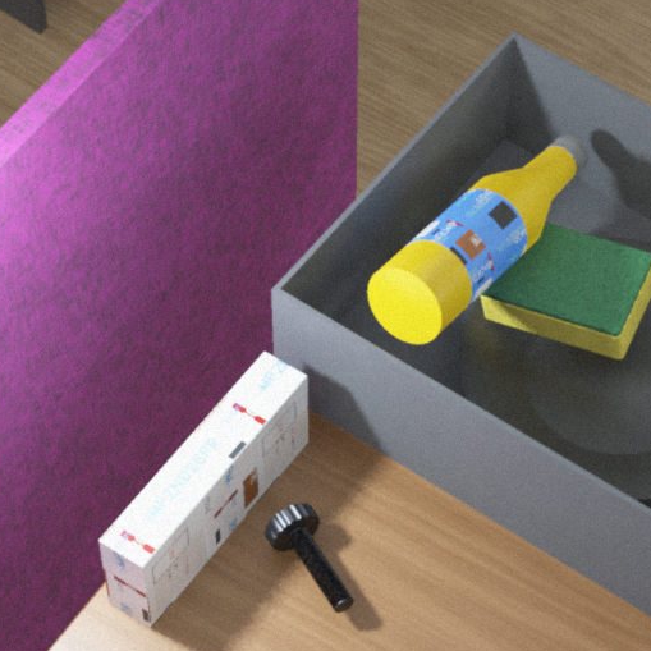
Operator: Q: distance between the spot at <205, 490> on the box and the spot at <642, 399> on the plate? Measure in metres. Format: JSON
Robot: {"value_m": 0.35}
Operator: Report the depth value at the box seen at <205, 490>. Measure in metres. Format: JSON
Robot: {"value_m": 1.65}
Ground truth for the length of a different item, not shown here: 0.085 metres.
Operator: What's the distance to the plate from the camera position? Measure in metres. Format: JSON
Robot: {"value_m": 1.8}
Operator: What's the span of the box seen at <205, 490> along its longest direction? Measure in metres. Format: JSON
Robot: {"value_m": 0.2}
